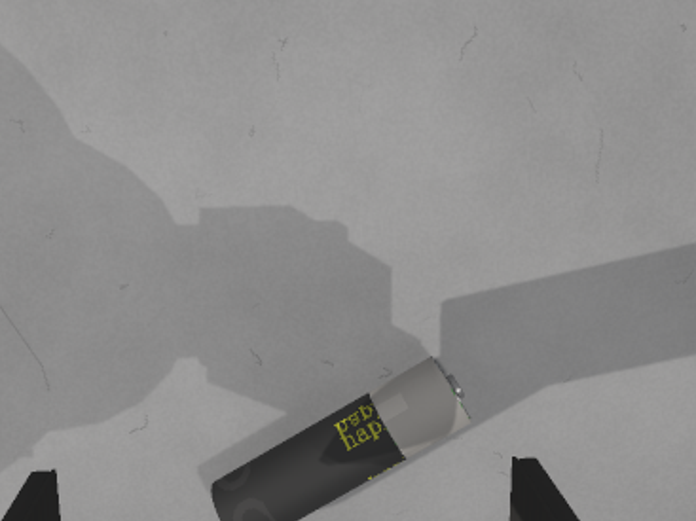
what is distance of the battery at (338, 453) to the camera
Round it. The depth is 0.15 m.
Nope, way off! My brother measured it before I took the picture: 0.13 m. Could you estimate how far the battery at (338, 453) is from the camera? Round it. The camera is 0.13 m from the battery at (338, 453).
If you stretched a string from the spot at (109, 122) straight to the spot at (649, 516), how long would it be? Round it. Straight line: 0.12 m.
